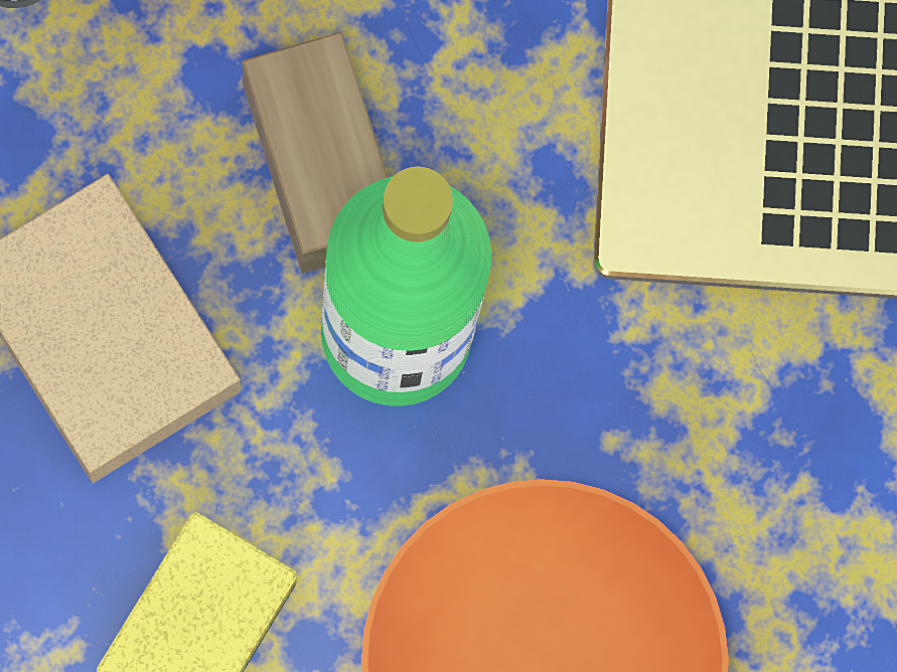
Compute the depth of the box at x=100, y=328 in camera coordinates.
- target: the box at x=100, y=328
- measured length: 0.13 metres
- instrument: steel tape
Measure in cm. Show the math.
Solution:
True size: about 13.0 cm (from the question)
Opposite edges: (33, 220), (168, 435)
Size in the image = sqrt((168 - 33)^2 + (435 - 220)^2) = 254 px
Focal length: about 4230 px
Depth = focal length * true size / size in the image = 4230 * 13.0 / 254 = 216.5 cm
